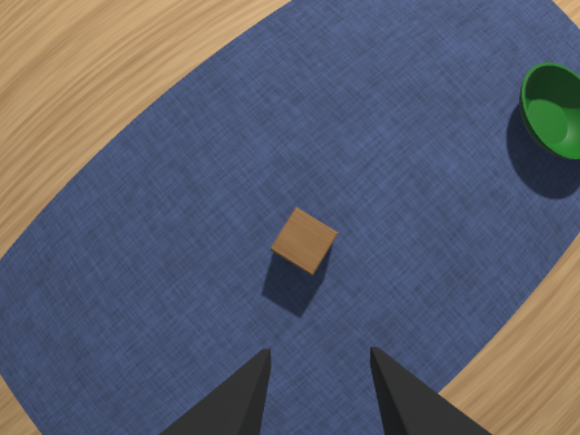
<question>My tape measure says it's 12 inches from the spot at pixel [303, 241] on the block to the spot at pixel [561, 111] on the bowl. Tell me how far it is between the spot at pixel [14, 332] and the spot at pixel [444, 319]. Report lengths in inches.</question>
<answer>16.4</answer>
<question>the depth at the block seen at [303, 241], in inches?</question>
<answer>11.5</answer>
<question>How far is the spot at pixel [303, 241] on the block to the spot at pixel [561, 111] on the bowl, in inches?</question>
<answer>12</answer>
